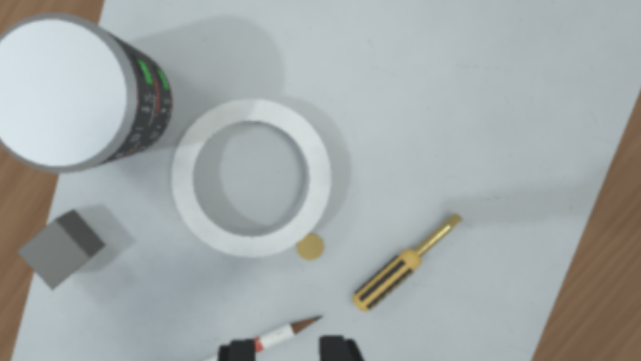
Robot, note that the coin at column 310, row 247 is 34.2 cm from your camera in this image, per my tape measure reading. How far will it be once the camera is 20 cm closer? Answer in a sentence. That comes to 14.2 cm.
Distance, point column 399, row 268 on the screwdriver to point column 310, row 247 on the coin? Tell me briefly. 6.2 cm
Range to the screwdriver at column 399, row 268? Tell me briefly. Depth: 34 cm.
